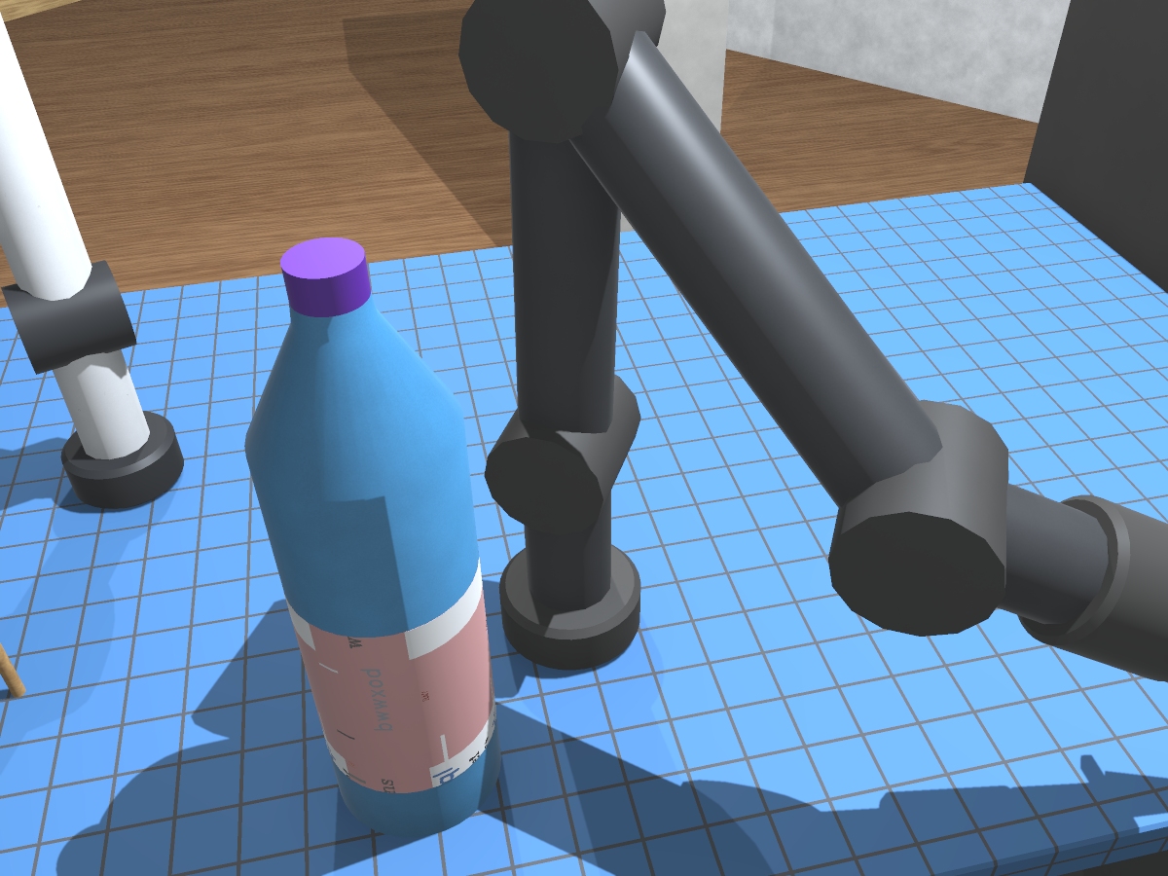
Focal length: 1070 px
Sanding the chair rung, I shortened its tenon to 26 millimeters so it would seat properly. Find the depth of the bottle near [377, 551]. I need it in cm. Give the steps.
Physical size ≈ 8.4 cm
Edges: (271, 548), (475, 525)
Apparent size = sqrt((475 - 271)^2 + (548 - 525)^2) = 205 px
Distance = focal length * physical size / apparent size = 1070 * 8.4 / 205 = 43.8 cm
